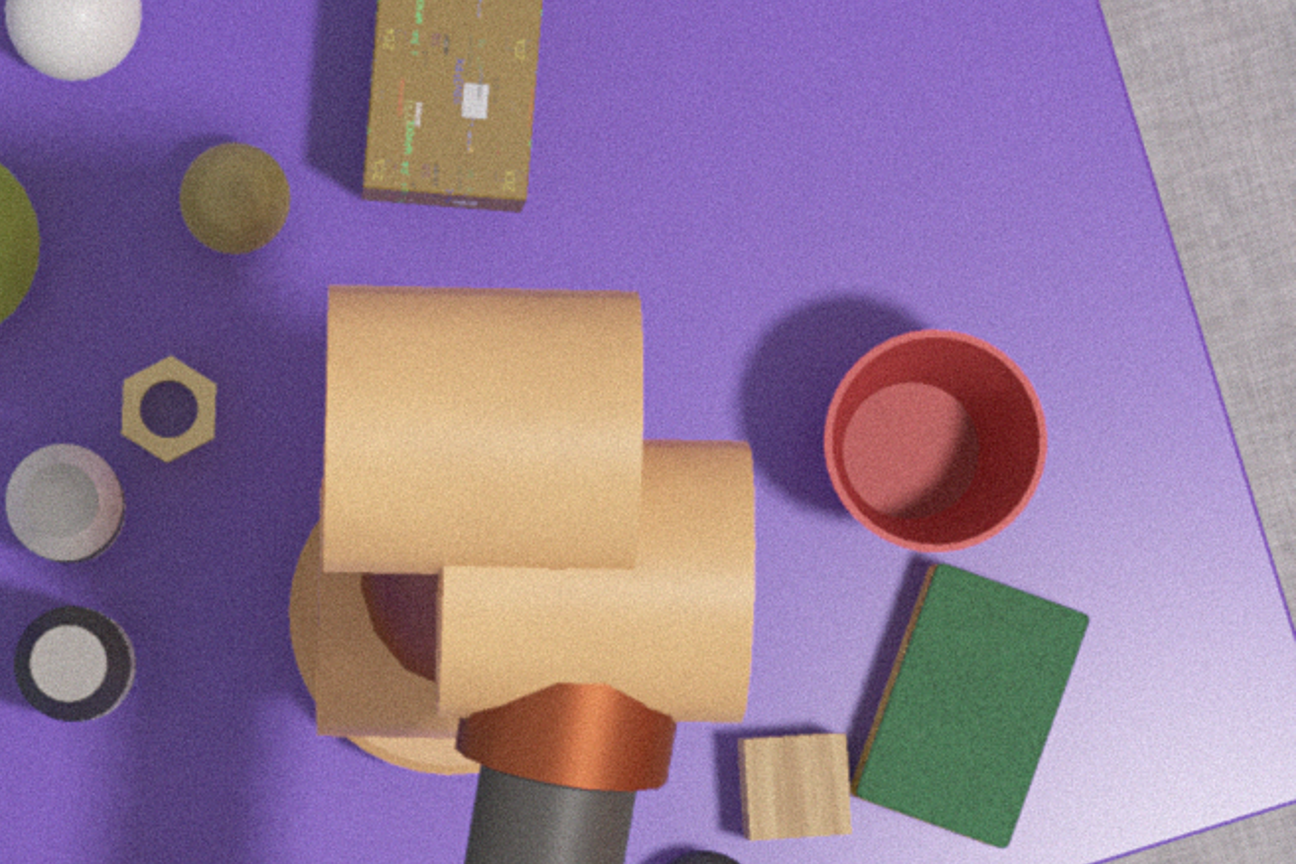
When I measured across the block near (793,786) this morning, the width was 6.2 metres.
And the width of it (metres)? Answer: That 6.2 metres doesn't fit this picture. I'd estimate 0.04 metres.
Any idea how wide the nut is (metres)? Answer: 0.04 metres
